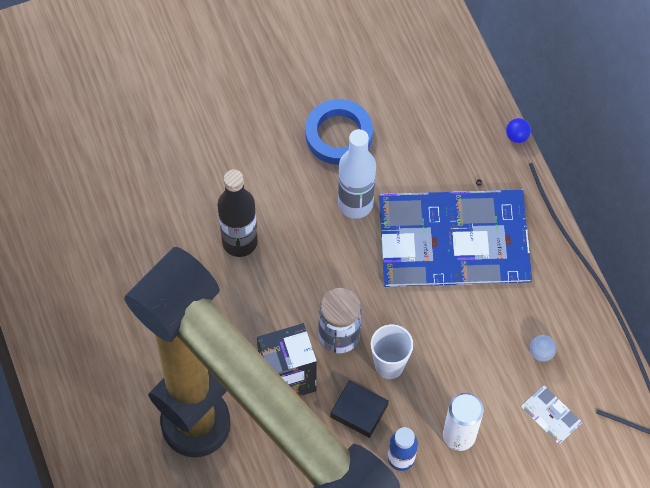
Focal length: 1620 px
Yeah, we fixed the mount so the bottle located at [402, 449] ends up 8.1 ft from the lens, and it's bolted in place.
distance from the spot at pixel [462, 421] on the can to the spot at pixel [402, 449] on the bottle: 0.3 ft
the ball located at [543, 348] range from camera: 8.5 ft
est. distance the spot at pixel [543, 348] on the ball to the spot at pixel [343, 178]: 1.4 ft
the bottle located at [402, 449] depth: 8.1 ft
